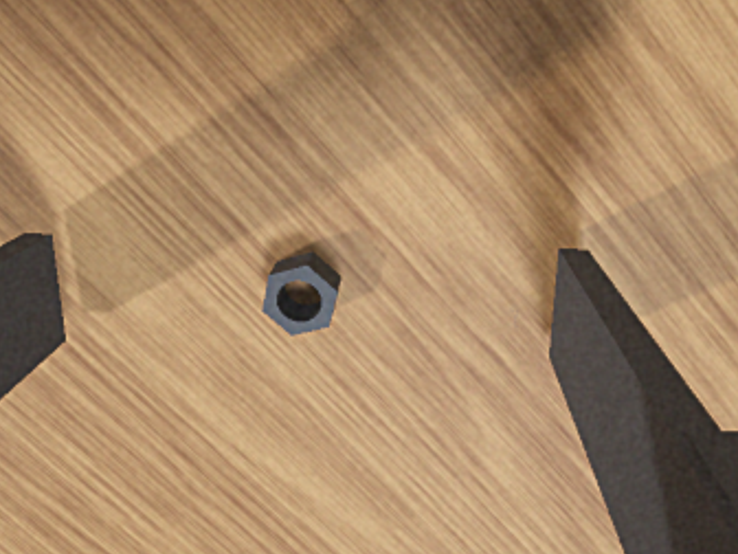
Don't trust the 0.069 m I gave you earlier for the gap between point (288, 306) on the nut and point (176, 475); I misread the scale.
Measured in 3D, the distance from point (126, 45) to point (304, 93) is 0.032 m.
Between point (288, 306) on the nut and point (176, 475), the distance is 0.051 m.
